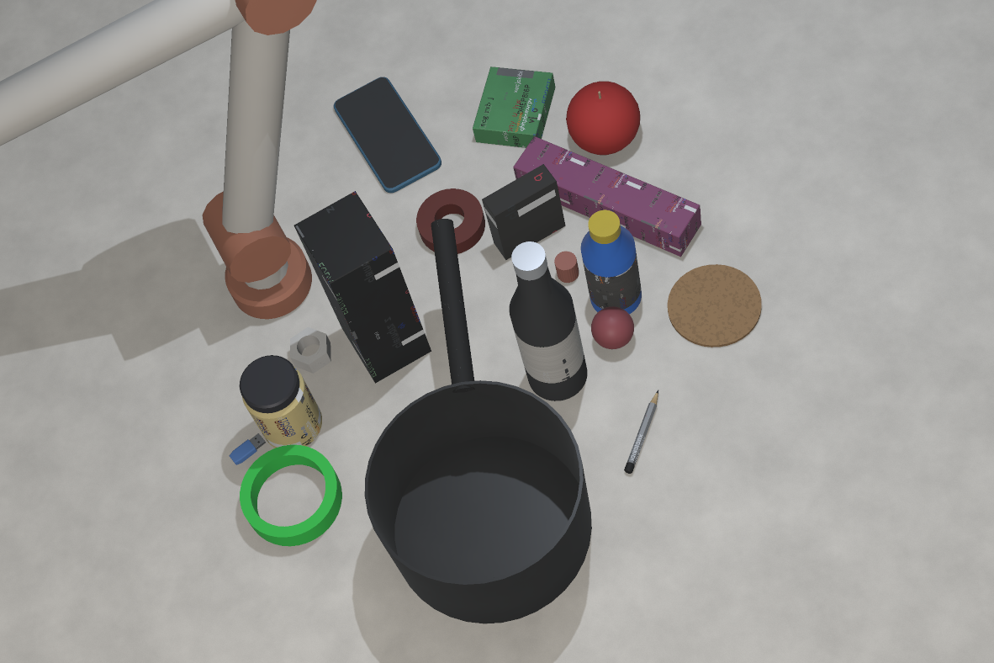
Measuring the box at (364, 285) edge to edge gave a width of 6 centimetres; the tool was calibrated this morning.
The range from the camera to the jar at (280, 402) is 133 centimetres.
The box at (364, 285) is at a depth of 129 centimetres.
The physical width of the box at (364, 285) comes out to 6 centimetres.
